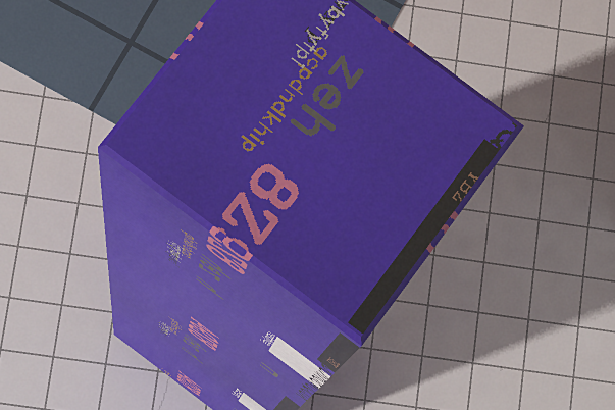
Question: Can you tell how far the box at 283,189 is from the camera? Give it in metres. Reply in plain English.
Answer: Estimated at 0.239 m.

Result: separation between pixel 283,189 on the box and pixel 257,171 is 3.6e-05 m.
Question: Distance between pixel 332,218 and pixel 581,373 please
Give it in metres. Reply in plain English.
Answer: approx 0.212 m

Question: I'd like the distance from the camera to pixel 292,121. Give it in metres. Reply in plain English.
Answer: About 0.241 m from the camera.

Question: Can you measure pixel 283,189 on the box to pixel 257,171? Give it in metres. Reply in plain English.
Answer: 3.6e-05 m can't be right. It looks like about 0.004 m.

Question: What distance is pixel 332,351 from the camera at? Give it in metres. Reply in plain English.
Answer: Approximately 0.254 m.

